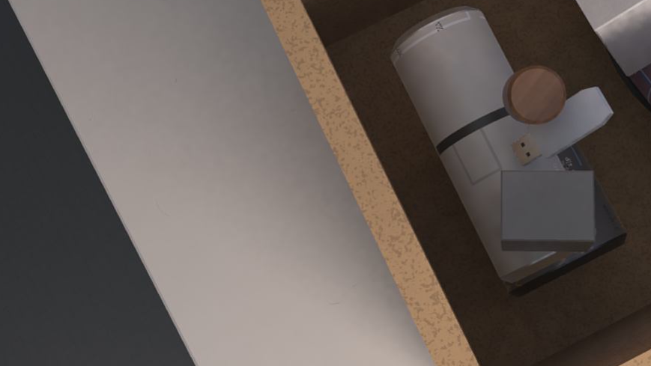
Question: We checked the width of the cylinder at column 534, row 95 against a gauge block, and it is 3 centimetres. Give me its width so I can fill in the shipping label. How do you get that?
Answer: True span = 3.0 cm, as given
Answer: 3.0 cm
